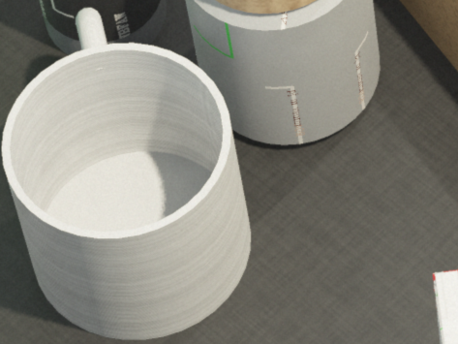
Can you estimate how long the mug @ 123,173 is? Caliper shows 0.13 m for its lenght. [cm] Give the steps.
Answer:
Physical size ≈ 13.0 cm, as given
There's nothing to calculate: the length is 13.0 cm.
